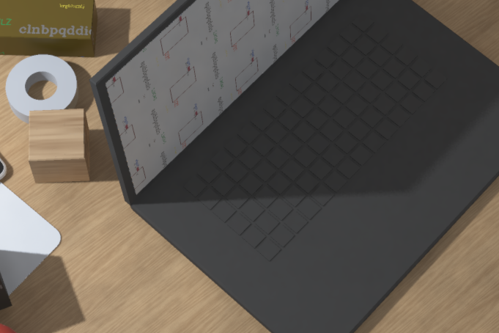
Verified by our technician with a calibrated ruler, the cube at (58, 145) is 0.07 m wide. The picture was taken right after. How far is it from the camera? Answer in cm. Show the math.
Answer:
Real span: about 7.0 cm (as stated)
Opposite edges: (28, 146), (88, 145)
Span in the image = sqrt((88 - 28)^2 + (146 - 145)^2) = 60 px
Focal length: about 1340 px
Depth = focal length * real span / span in the image = 1340 * 7.0 / 60 = 156.3 cm
